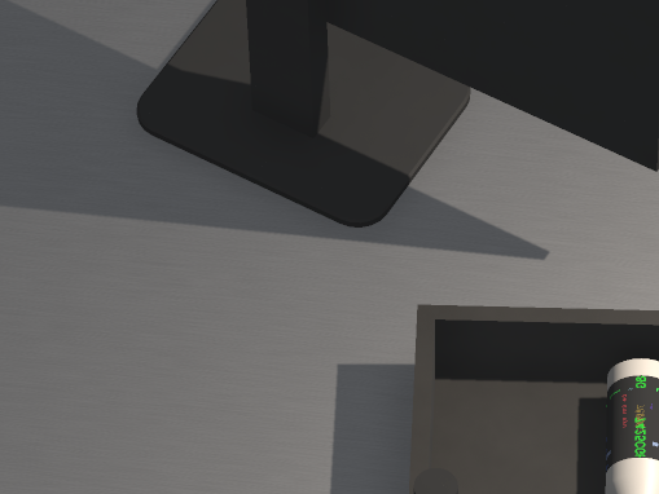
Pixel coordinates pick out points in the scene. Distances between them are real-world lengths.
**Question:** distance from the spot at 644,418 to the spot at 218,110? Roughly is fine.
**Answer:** Roughly 0.5 m.

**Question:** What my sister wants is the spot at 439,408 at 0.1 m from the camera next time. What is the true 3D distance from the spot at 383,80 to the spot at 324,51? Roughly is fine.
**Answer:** About 0.1 m, straight-line.

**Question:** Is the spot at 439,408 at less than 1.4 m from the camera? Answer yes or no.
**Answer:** No.

